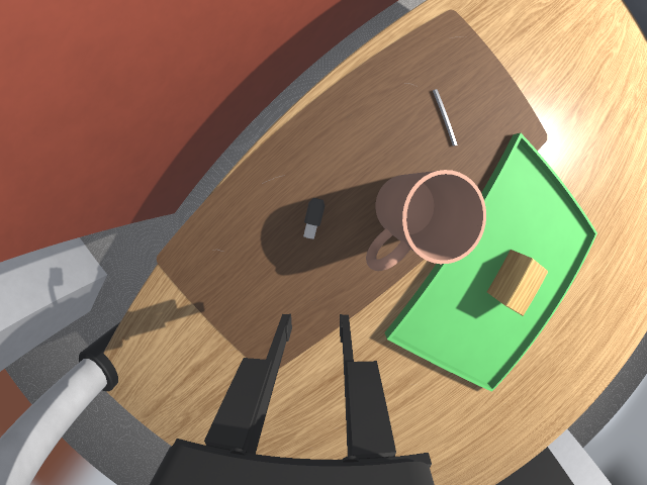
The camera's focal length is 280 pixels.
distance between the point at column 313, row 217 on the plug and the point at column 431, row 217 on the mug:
132mm
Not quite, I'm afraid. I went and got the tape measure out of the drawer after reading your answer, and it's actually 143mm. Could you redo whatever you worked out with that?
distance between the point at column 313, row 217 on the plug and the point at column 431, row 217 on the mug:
143mm
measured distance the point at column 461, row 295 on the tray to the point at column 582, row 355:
422mm
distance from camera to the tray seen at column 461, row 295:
343mm
